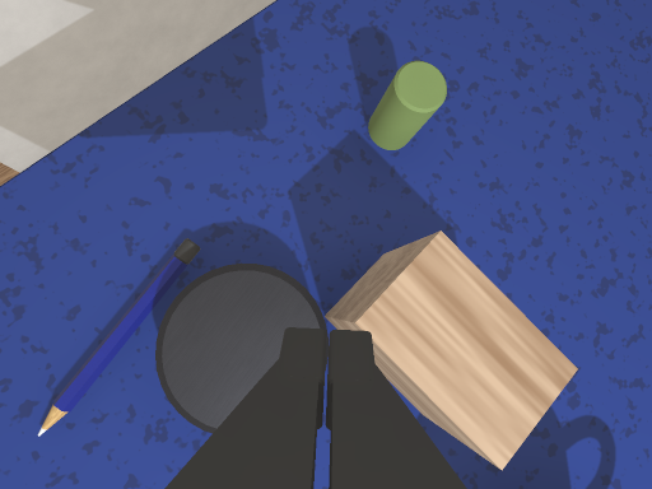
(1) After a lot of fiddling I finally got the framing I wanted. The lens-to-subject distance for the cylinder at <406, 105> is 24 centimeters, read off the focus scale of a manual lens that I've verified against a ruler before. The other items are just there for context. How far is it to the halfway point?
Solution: 12 centimeters.
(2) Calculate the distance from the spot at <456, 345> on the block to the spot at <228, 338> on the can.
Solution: 12.2 centimeters.
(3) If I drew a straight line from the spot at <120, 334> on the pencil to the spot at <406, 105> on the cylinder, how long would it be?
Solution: 22.1 centimeters.
